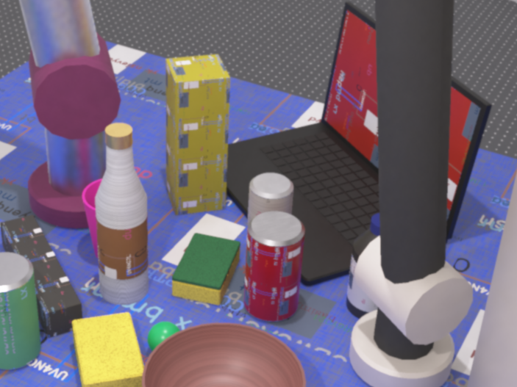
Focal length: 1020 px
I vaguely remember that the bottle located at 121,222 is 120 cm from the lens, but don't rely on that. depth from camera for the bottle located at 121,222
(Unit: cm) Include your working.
True span ≈ 5.8 cm
Endpoints: (95, 214), (146, 212)
Apparent span = √((146 − 95)² + (214 − 212)²) = 51 px
Distance = focal length × true span ÷ apparent span = 1020 × 5.8 ÷ 51 = 116.0 cm
